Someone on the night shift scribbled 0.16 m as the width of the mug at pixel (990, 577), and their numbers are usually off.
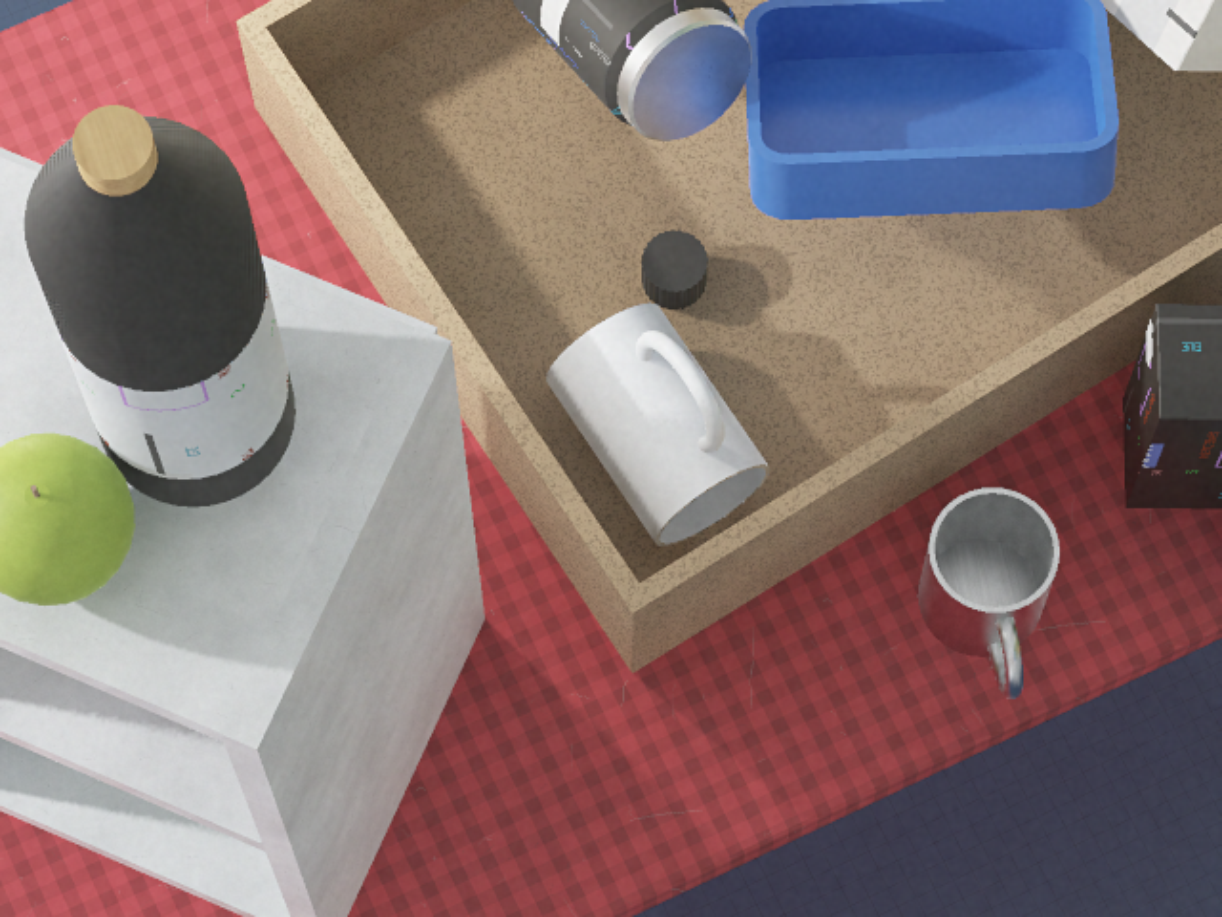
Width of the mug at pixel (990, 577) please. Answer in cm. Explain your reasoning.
Depth ≈ 217.1 cm
Edges: (922, 569), (1044, 604)
Apparent size = sqrt((1044 - 922)^2 + (604 - 569)^2) = 127 px
Focal length ≈ 4080 px
Physical size = depth * apparent size / focal length = 217.1 * 127 / 4080 = 6.8 cm
